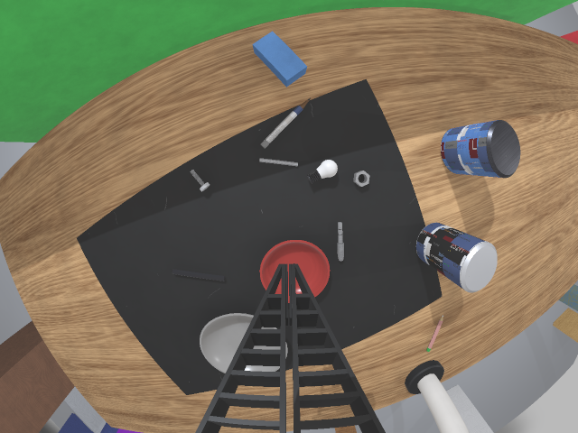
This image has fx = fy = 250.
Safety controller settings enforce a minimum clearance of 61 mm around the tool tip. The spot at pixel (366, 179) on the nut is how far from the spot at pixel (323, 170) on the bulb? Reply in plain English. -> Somewhere around 63 mm.
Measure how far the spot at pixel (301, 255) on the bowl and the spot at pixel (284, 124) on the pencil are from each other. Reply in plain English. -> The distance is about 179 mm.
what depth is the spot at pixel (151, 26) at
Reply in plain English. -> I'd say 350 mm.
